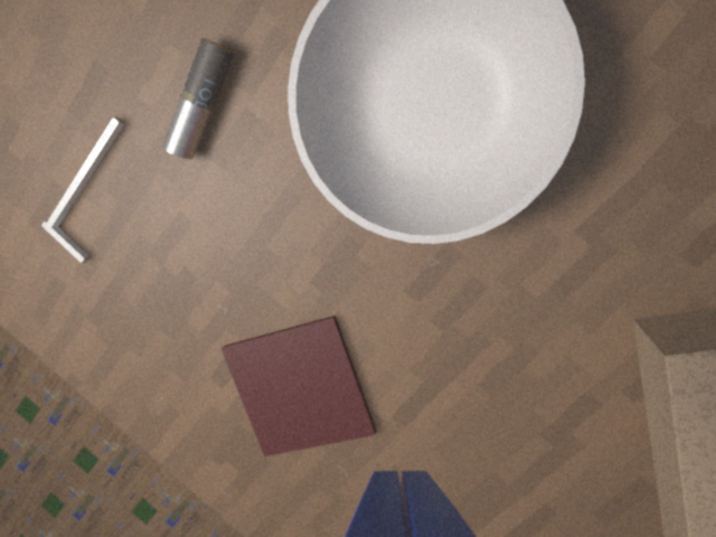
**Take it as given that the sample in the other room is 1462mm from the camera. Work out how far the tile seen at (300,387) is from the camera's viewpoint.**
approx. 253mm

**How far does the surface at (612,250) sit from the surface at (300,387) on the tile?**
approx. 153mm

